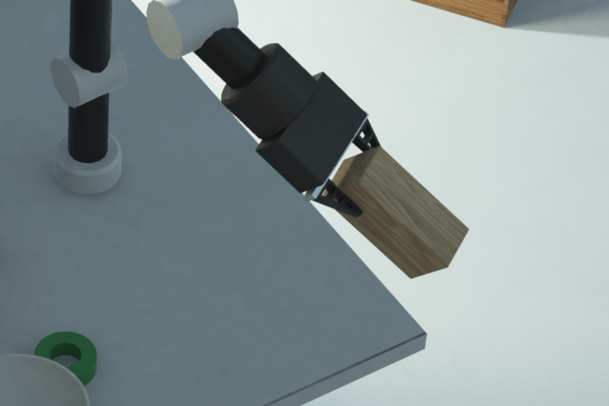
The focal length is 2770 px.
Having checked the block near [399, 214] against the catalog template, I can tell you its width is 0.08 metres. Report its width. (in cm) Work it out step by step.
Real size = 8.0 cm (given)
There's nothing to calculate: the width is 8.0 cm.
